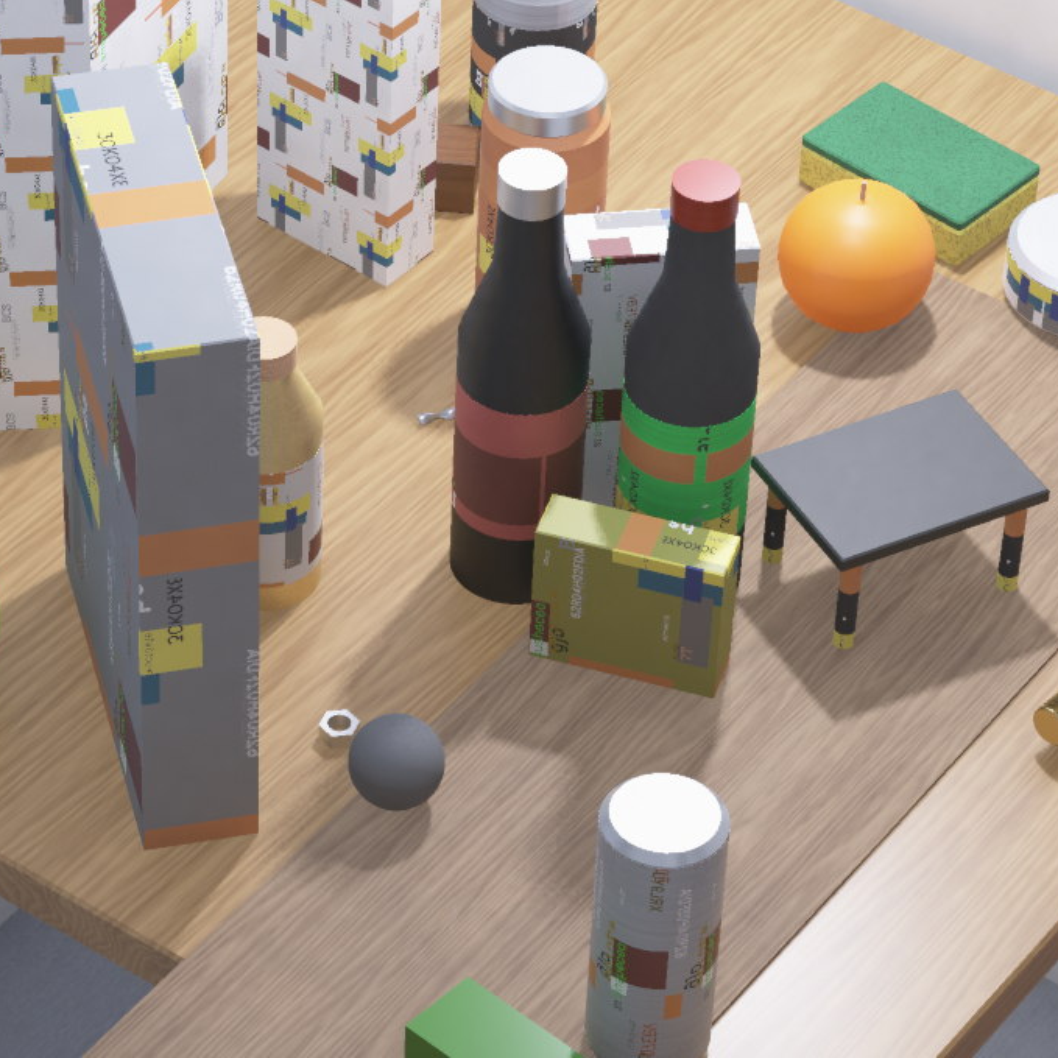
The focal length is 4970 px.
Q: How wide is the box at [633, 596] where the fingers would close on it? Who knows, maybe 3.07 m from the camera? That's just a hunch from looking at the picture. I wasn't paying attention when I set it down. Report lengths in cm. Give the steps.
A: Distance ≈ 222.2 cm
Opposite edges: (533, 573), (732, 619)
Size in the image = sqrt((732 - 533)^2 + (619 - 573)^2) = 204 px
Physical size = distance * size in the image / focal length = 222.2 * 204 / 4970 = 9.1 cm
